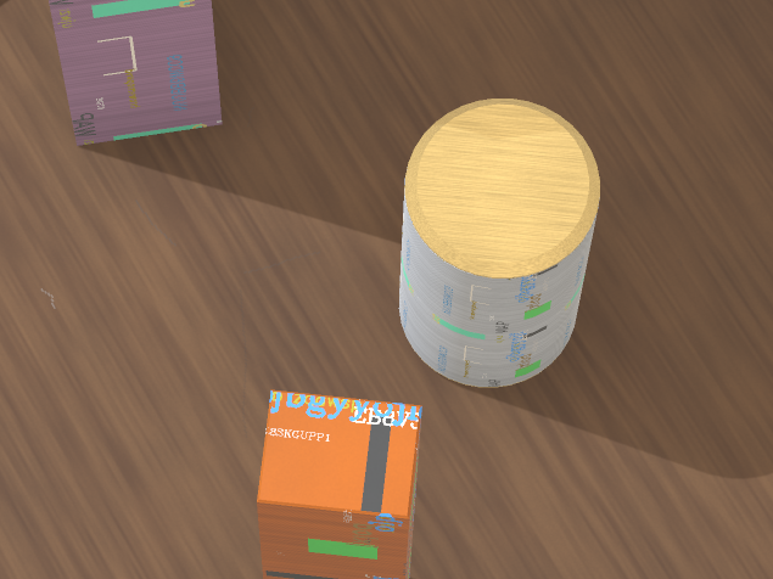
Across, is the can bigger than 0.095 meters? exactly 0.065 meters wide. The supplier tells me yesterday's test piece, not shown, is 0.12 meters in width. no
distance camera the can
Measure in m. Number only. 1.088
